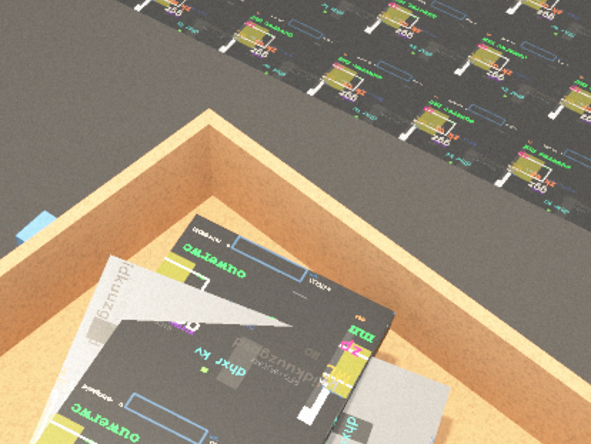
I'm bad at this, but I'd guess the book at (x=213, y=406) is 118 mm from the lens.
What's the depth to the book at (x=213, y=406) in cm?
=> Around 95.1cm.
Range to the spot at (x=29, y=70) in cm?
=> Around 122.7cm.
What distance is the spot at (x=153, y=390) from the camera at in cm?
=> Around 95cm.
